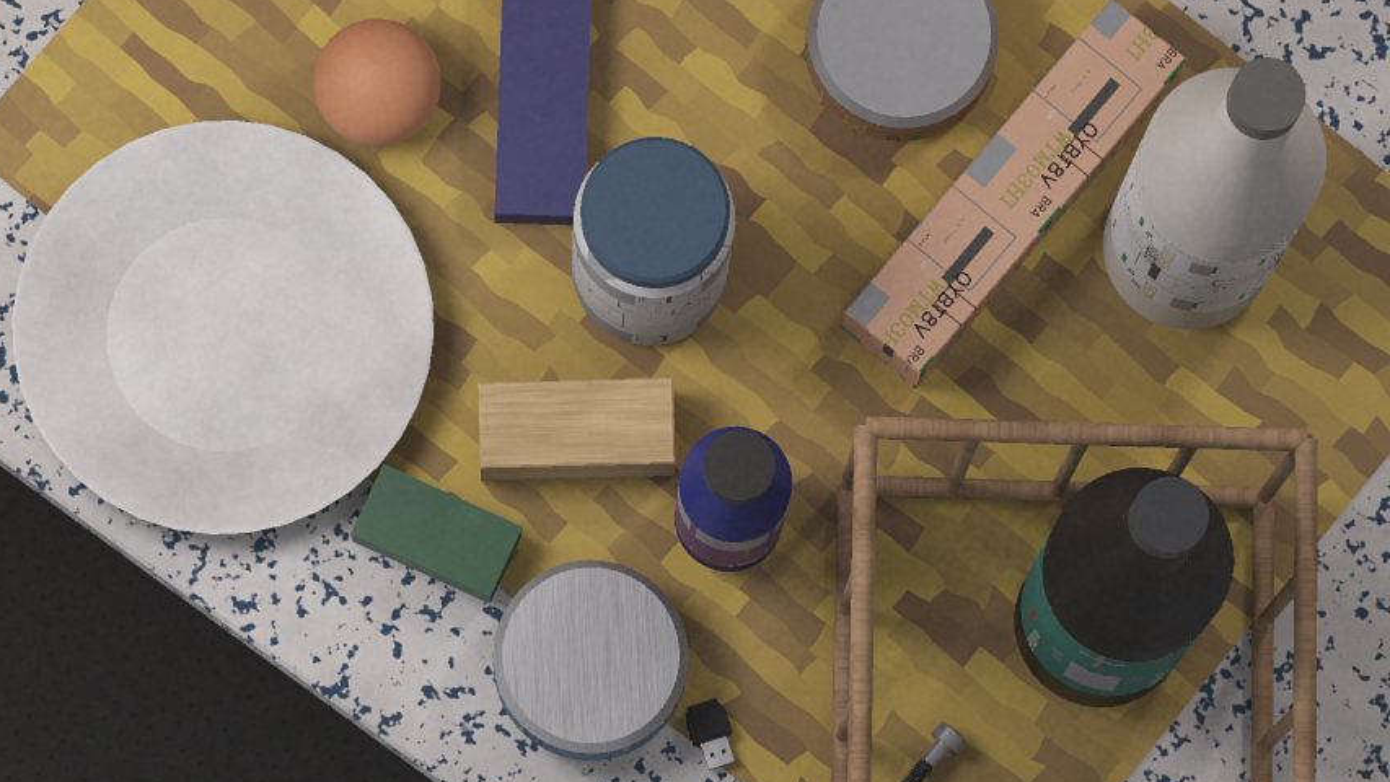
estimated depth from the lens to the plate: 2.69 meters.
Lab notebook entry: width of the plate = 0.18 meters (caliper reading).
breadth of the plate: 0.18 meters.
